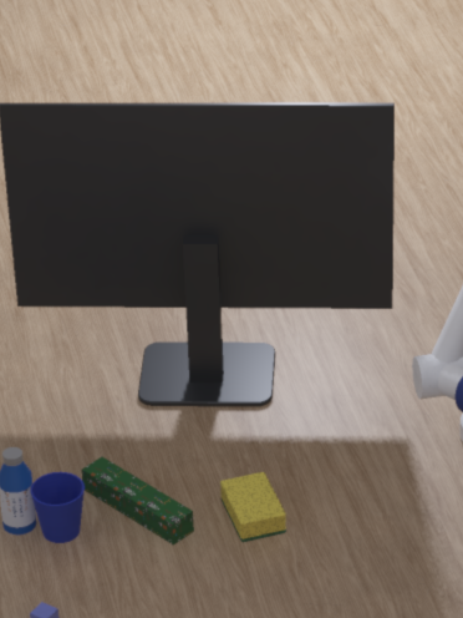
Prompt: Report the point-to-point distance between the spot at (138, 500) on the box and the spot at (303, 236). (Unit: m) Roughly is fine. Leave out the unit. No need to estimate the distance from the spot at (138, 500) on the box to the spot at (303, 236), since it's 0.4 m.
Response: 0.4

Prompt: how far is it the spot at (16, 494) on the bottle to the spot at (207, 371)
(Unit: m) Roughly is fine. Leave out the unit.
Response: 0.4

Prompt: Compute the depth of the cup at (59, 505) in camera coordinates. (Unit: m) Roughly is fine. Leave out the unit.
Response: 2.9

